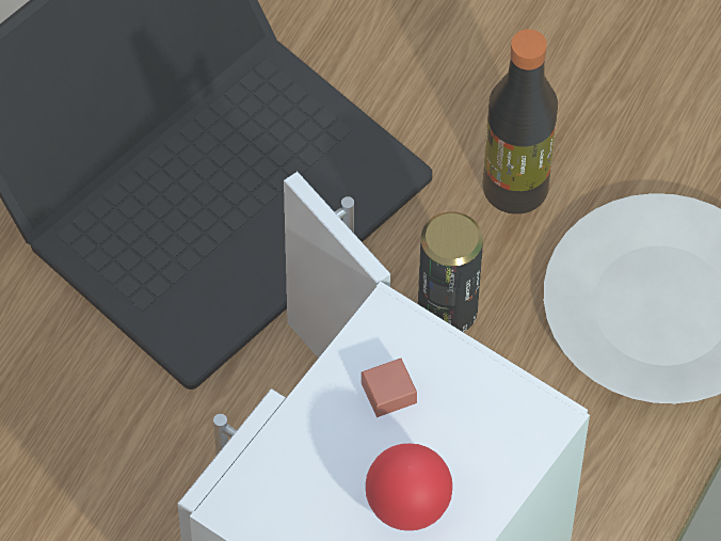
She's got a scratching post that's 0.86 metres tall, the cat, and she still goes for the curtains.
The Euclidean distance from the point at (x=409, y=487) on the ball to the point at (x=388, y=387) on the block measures 0.11 metres.
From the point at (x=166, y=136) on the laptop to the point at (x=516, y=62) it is 0.37 metres.
